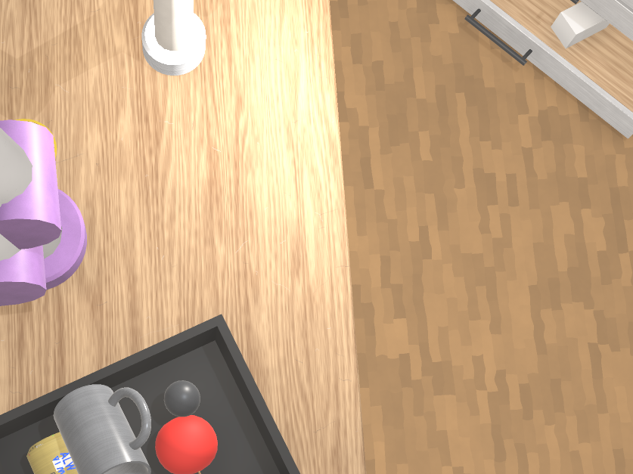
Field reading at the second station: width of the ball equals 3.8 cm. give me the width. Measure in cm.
3.8
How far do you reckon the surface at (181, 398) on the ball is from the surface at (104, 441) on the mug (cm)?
10.9
